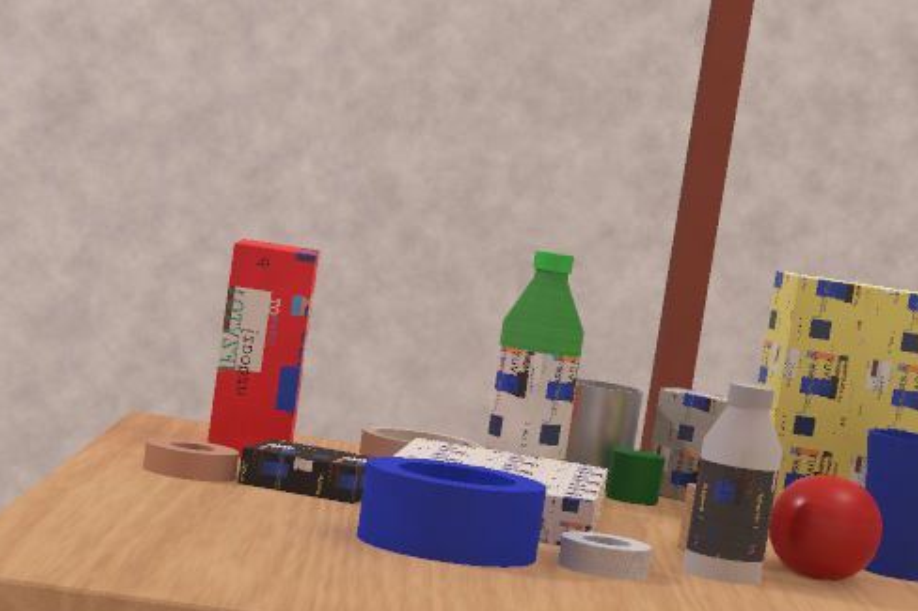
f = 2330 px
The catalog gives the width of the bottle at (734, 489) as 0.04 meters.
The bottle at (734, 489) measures 0.04 meters across.
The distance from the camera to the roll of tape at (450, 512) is 1.16 meters.
